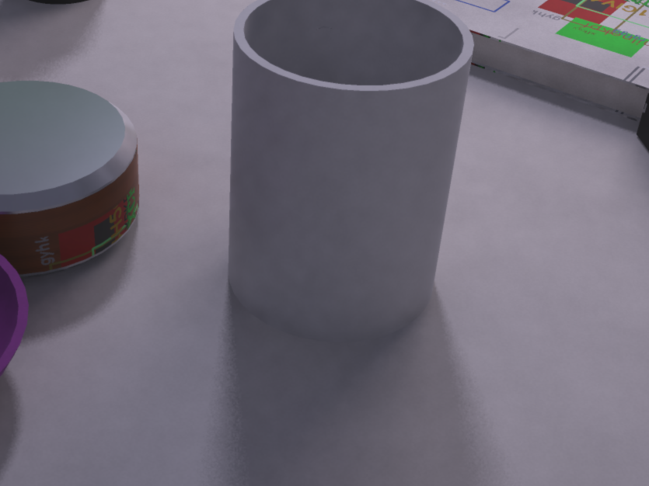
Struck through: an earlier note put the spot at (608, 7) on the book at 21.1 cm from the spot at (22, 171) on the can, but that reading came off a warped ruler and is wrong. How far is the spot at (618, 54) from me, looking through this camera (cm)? 49 cm
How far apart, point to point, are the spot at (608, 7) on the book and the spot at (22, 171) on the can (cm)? 31.2 cm
